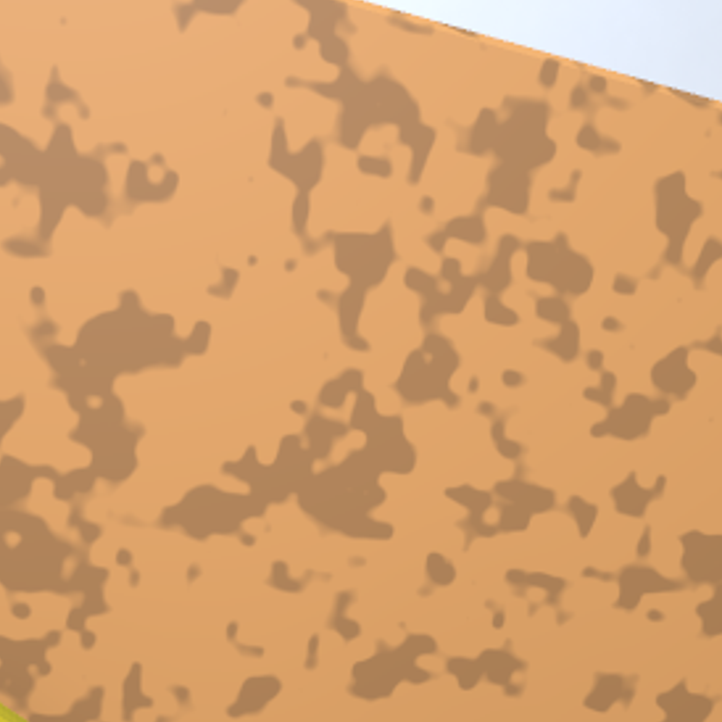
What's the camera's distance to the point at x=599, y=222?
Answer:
14.6 cm
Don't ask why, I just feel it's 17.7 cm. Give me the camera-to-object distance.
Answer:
14.6 cm
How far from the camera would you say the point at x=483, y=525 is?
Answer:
14.2 cm
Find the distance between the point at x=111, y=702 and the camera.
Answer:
12.7 cm
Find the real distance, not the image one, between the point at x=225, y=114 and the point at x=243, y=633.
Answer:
8 cm
